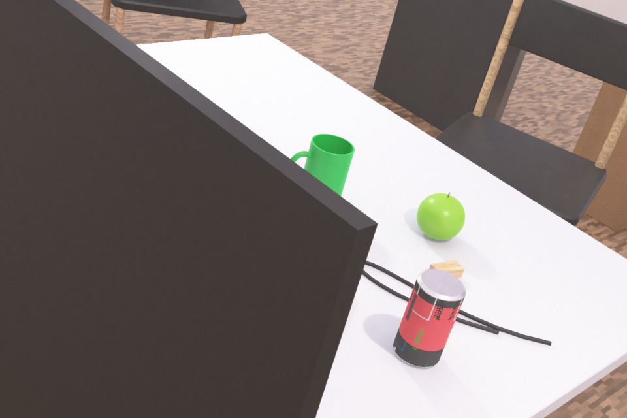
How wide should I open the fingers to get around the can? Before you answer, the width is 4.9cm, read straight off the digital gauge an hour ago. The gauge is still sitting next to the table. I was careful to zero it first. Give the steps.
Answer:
Physical size = 4.9 cm, as given
No estimate is needed, so the answer is 4.9 cm.
